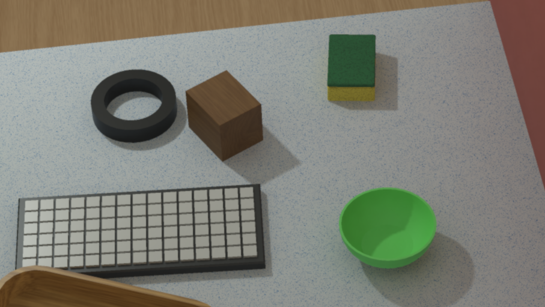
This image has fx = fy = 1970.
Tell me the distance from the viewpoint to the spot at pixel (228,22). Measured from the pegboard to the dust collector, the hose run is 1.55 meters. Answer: 3.55 meters
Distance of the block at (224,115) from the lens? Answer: 2.45 meters
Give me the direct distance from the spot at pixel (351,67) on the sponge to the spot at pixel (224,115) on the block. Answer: 0.2 meters
